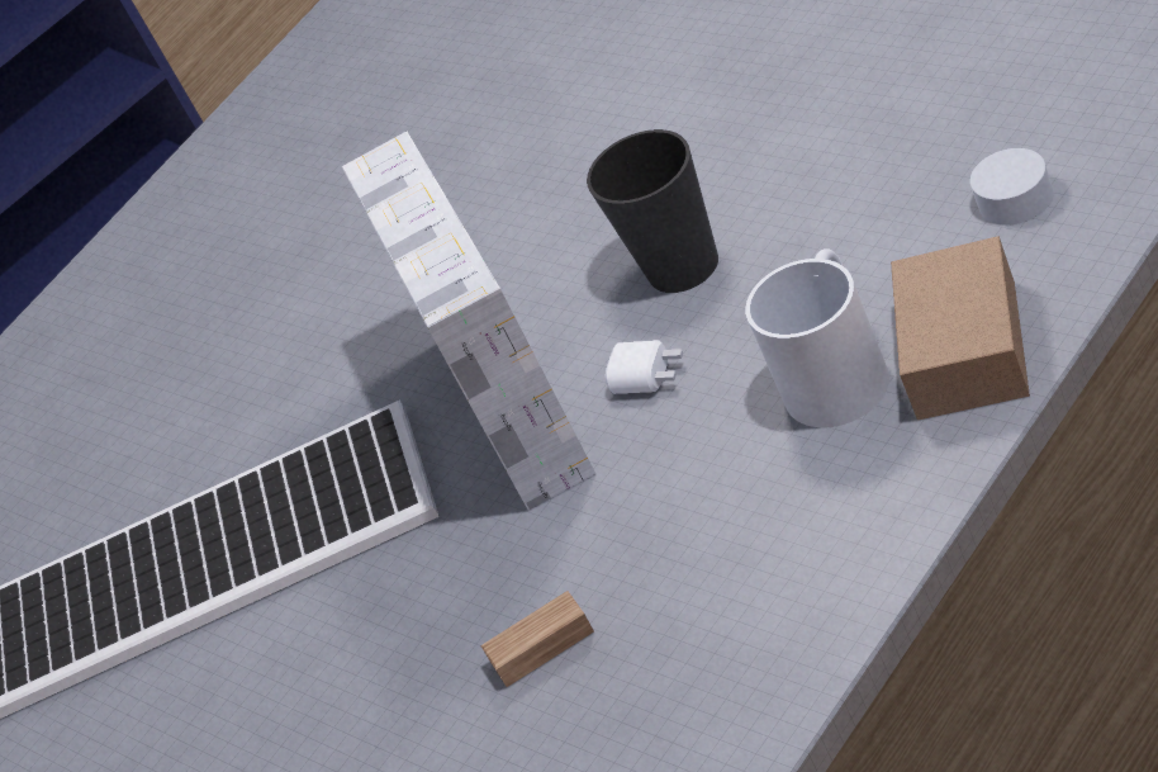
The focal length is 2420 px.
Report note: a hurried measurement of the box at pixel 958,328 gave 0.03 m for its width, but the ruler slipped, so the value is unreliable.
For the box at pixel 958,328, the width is 0.08 m.
